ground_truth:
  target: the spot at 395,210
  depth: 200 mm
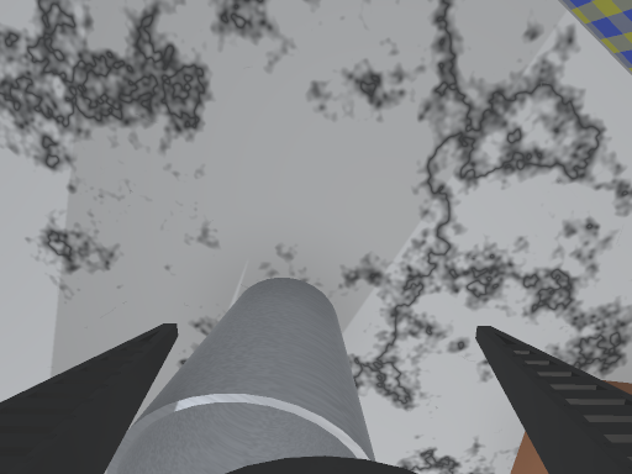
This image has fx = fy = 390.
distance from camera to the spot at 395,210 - 200 mm
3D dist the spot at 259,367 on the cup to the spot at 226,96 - 128 mm
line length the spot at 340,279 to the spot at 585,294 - 134 mm
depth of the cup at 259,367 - 124 mm
